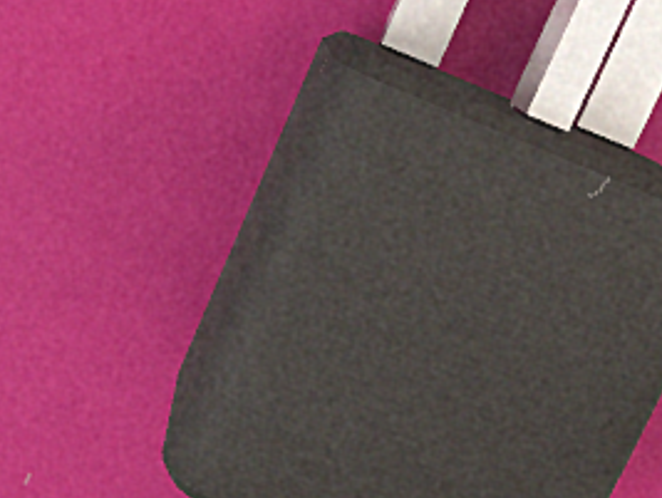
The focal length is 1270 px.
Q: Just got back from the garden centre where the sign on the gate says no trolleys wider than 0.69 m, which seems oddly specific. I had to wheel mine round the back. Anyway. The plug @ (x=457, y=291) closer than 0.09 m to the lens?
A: no
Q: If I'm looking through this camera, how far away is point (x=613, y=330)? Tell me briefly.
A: I'd estimate 0.114 m.
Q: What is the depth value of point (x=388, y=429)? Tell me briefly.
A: Looks like 0.115 m.
